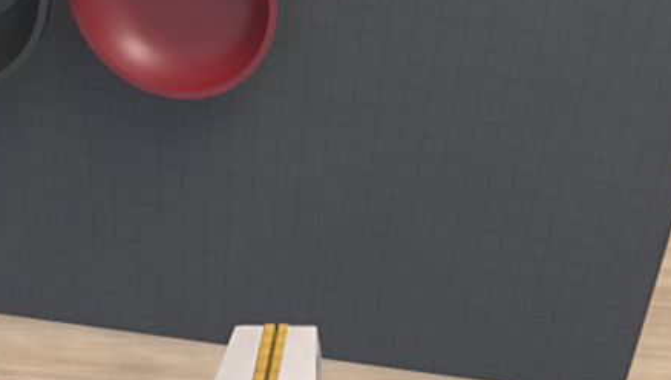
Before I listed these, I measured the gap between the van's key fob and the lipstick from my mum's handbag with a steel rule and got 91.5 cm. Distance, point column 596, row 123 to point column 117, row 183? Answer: 22 cm
